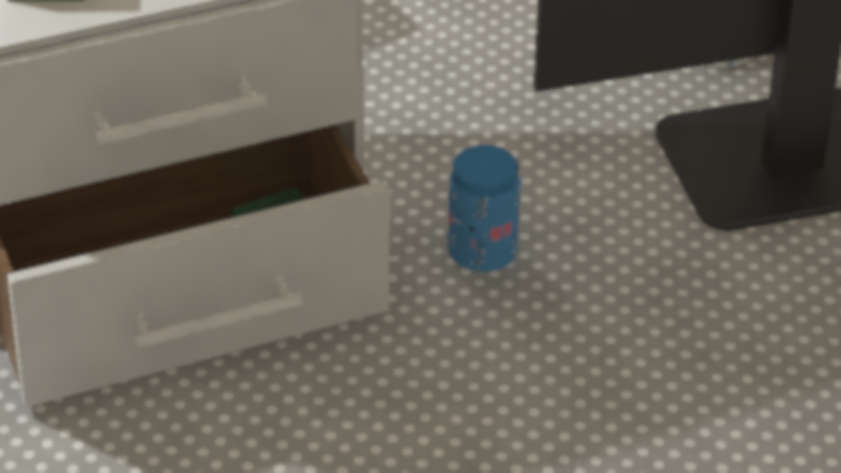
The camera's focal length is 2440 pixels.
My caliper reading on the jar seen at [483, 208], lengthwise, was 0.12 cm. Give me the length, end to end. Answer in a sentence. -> Roughly 0.12 m. The 0.12 cm figure must have the wrong number or unit.
